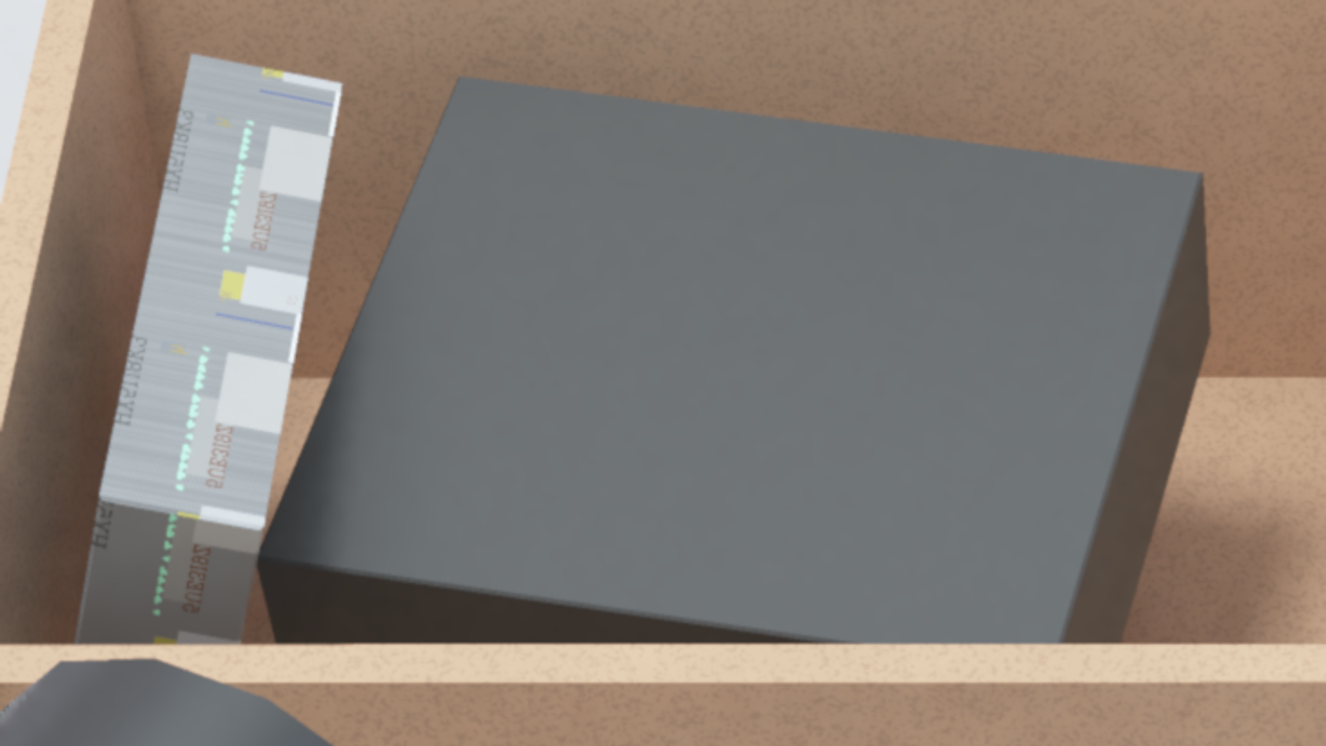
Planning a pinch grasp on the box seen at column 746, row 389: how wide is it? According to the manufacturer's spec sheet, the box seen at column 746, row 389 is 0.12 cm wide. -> That 0.12 cm doesn't fit this picture. I'd estimate 21 cm.
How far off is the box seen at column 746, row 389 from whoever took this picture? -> 143 cm
